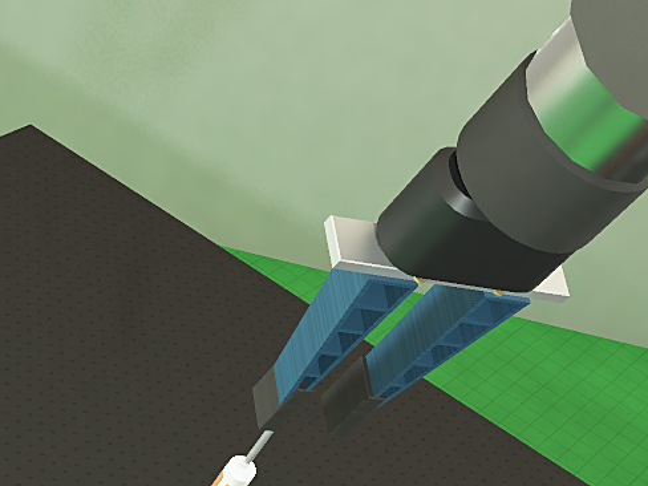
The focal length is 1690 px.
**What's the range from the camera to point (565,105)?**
20.8 inches.

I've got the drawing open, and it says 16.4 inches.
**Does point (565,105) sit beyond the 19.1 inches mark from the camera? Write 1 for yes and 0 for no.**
0

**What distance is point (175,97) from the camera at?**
92.5 inches.

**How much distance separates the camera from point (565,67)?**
16.4 inches.

